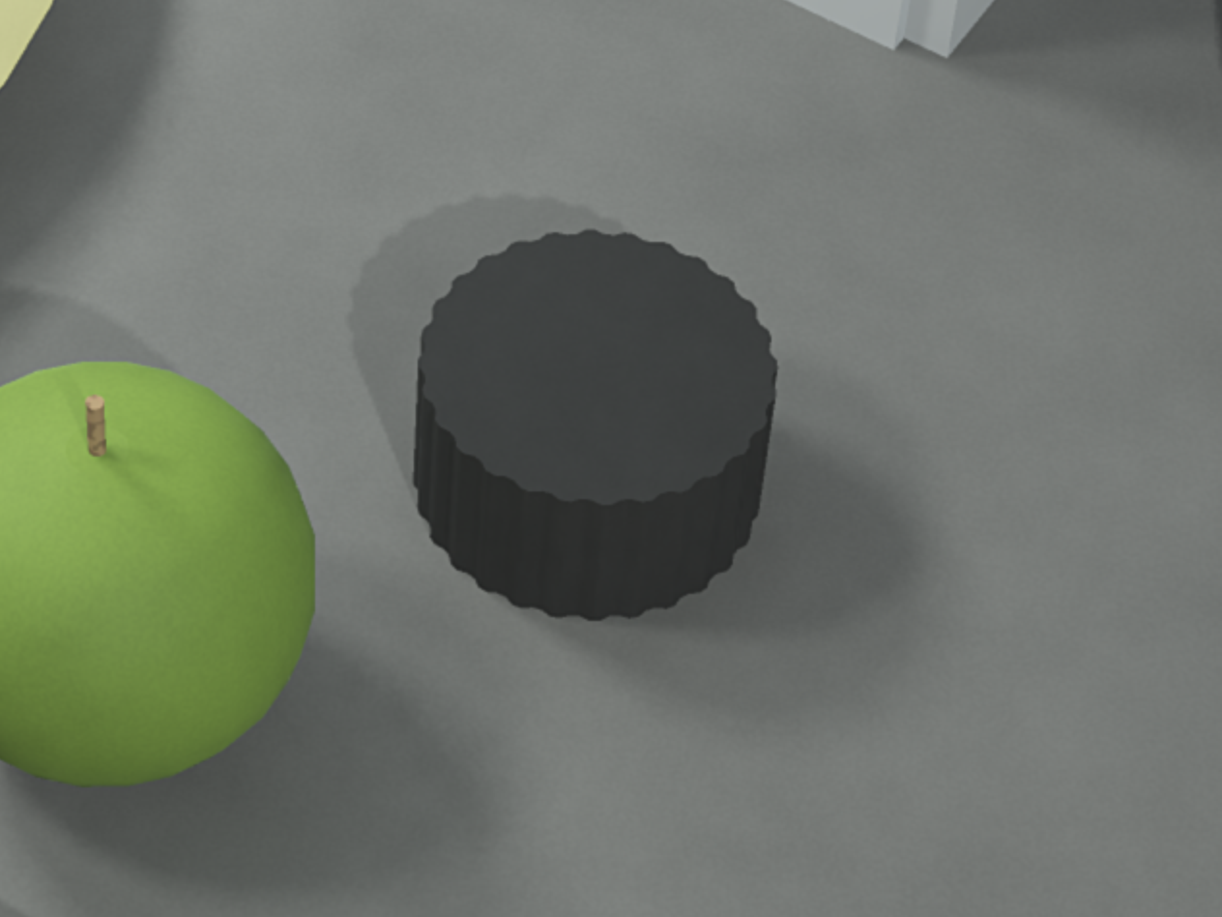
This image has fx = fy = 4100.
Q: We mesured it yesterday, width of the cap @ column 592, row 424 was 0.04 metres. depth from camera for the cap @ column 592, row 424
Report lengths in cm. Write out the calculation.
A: True size ≈ 4.0 cm (as stated)
Edge pixels: (417, 415), (768, 435)
Size in the image = √((768 − 417)² + (435 − 415)²) = 352 px
Distance = focal length × true size ÷ size in the image = 4100 × 4.0 ÷ 352 = 46.6 cm
